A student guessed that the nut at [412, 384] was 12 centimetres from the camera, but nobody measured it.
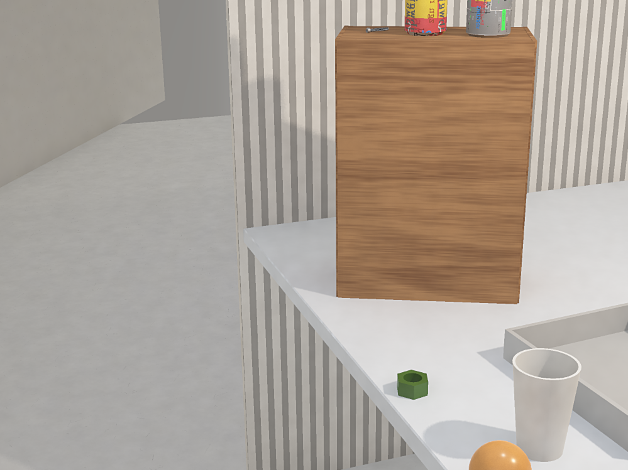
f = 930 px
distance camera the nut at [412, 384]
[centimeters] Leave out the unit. 119
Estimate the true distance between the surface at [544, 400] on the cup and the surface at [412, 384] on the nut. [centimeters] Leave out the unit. 21
